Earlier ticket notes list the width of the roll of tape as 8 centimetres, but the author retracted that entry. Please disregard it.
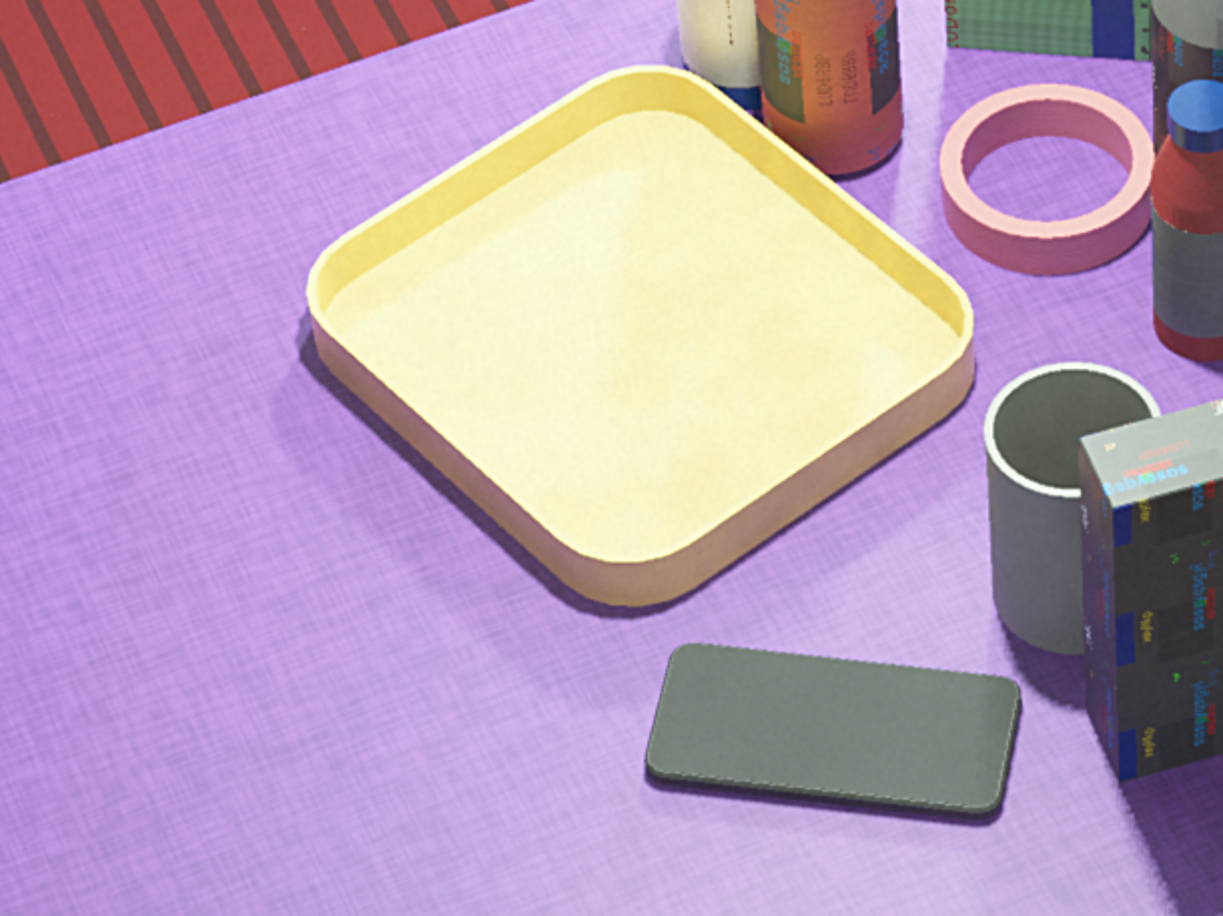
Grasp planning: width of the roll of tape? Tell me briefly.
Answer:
Close to 9 centimetres.
